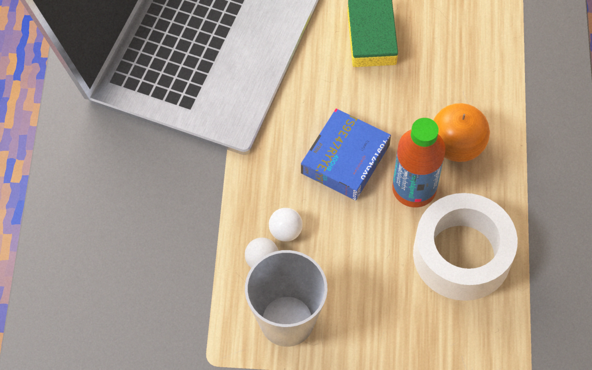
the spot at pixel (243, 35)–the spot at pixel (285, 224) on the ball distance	0.3 meters.
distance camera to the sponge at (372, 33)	1.5 meters.
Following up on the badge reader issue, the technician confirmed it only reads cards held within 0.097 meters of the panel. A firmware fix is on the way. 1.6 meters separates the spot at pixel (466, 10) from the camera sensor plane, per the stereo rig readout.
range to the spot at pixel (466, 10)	1.6 meters.
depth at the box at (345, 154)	1.5 meters.
